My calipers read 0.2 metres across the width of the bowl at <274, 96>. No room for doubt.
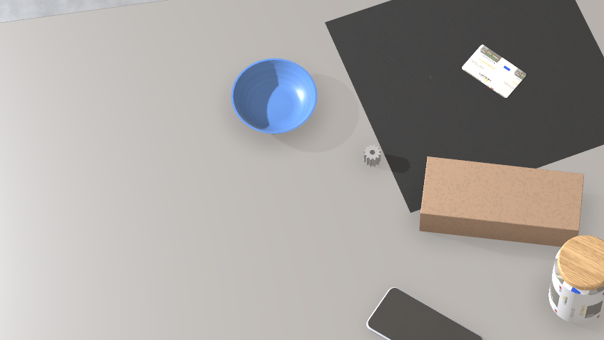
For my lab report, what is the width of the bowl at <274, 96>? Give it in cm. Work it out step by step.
True span = 20.0 cm (given)
So the width is 20.0 cm.
